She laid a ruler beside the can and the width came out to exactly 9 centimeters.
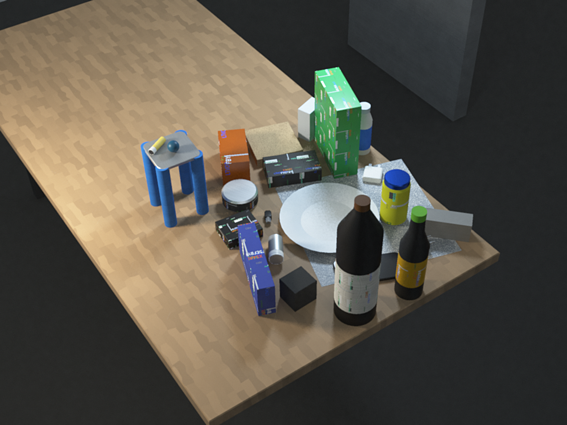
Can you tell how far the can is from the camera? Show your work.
Actual size: about 9.0 cm (as stated)
Opposite edges: (221, 196), (257, 194)
Apparent size = sqrt((257 - 221)^2 + (196 - 194)^2) = 36 px
Focal length: about 820 px
Distance = focal length * actual size / apparent size = 820 * 9.0 / 36 = 205.0 cm
